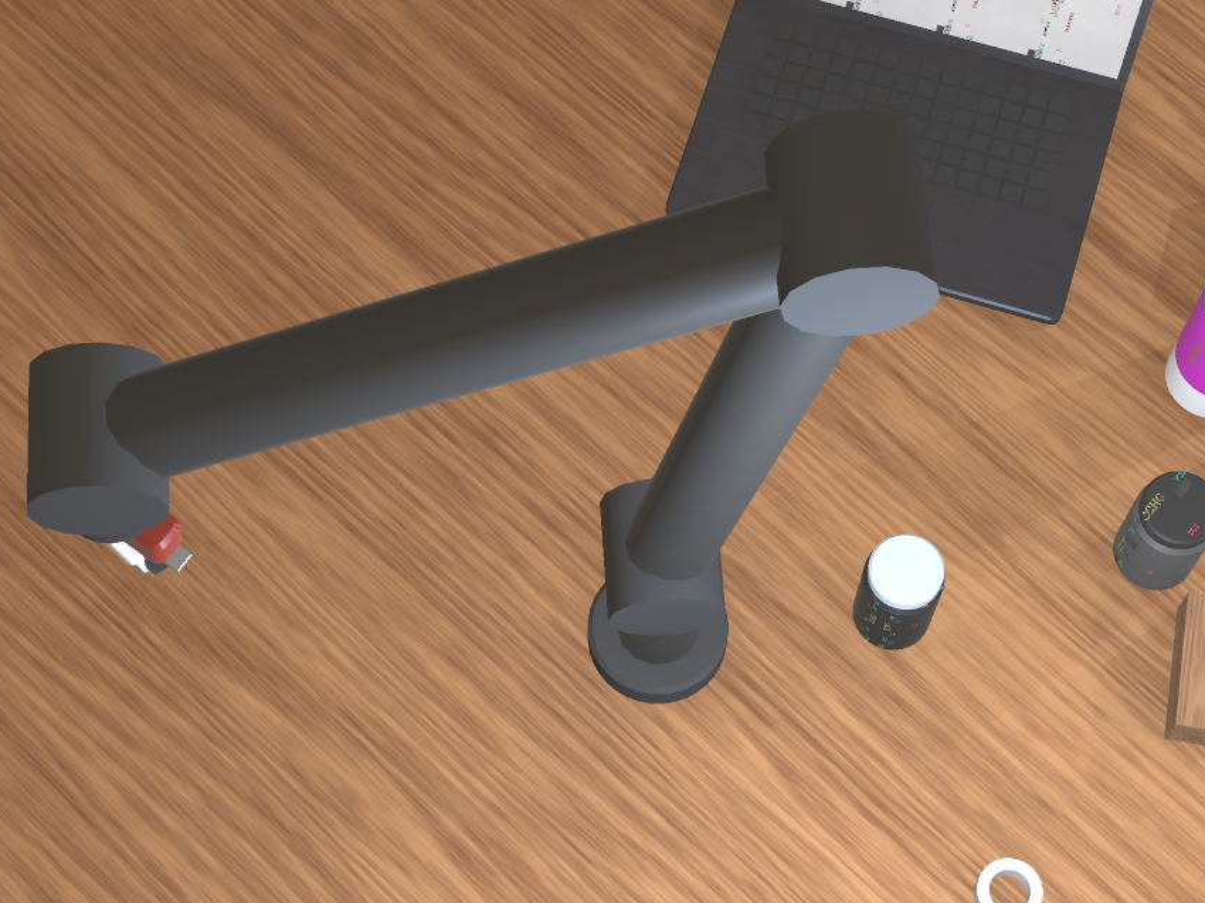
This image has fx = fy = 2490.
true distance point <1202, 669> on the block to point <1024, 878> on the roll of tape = 0.22m.
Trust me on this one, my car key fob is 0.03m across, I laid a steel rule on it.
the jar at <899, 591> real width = 0.06m.
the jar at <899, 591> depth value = 1.89m.
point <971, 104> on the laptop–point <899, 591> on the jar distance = 0.5m.
